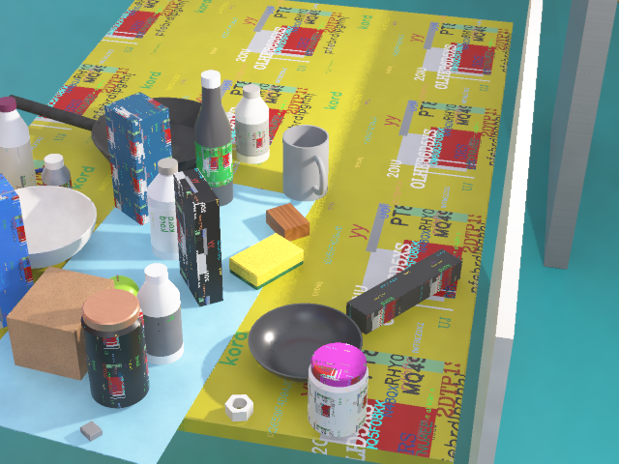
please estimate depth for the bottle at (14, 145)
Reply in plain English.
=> Looks like 1.78 m.
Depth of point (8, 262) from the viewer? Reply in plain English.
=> That's 1.52 m.
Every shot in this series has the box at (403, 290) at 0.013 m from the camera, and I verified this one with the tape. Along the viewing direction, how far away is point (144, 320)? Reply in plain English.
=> Somewhere near 1.48 m.
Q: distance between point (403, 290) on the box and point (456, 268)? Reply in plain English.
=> Approximately 0.11 m.
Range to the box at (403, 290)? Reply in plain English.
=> 0.013 m can't be right. It looks like about 1.6 m.
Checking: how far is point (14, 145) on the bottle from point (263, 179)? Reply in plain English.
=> approx 0.42 m
